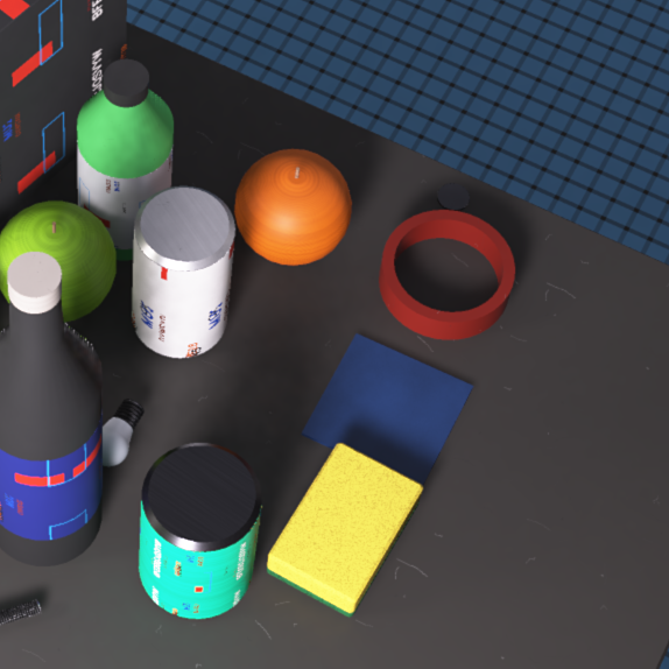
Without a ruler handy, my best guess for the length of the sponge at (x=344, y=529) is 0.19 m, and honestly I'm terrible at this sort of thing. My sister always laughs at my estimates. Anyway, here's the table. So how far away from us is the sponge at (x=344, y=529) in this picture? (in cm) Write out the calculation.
True size ≈ 10.1 cm
Endpoints: (305, 593), (382, 464)
Size in pixels = √((382 - 305)² + (593 - 464)²) = 150 px
Focal length ≈ 2340 px
Distance = focal length · true size / size in pixels = 2340 · 10.1 / 150 = 157.6 cm
